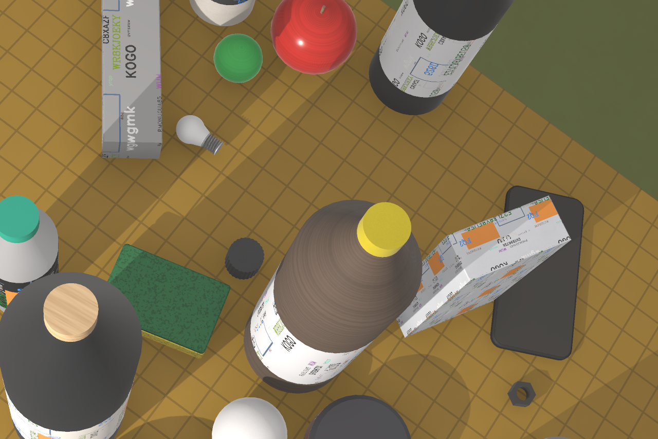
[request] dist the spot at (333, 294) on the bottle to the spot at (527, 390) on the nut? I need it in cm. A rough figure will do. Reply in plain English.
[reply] They're about 33 cm apart.
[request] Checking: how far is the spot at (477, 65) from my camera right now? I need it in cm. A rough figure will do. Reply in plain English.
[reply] It's roughly 197 cm from the lens.
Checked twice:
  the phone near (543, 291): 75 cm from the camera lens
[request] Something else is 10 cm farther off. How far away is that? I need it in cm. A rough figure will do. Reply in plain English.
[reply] That would be 85 cm.
